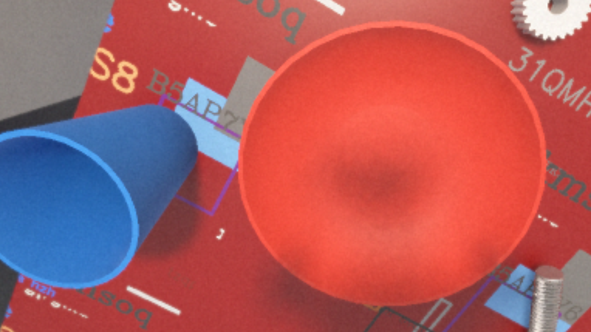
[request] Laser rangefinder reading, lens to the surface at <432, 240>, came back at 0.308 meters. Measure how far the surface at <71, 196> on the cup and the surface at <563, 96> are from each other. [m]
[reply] 0.329
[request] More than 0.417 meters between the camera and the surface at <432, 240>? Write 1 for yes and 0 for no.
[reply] 0
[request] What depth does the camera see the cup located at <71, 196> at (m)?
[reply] 0.29
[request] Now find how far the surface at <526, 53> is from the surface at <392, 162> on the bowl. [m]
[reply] 0.115
